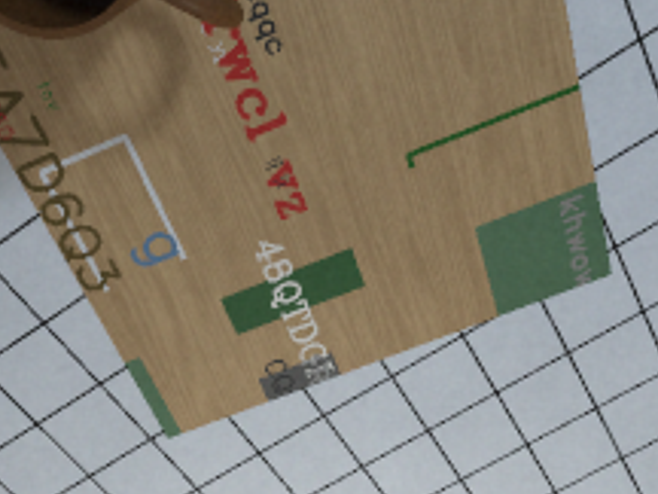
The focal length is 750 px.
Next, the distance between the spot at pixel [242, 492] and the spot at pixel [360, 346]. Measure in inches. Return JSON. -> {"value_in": 4.9}
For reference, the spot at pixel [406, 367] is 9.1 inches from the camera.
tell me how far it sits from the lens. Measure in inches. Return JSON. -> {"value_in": 9.1}
